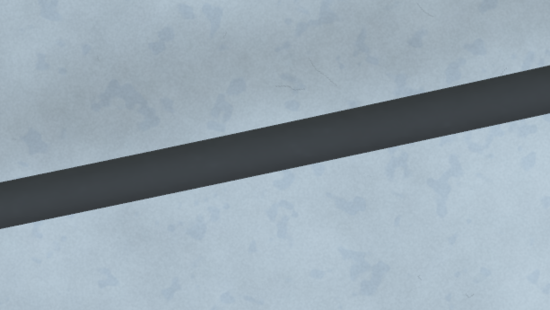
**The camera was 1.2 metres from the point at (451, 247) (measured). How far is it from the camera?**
1.2 metres.

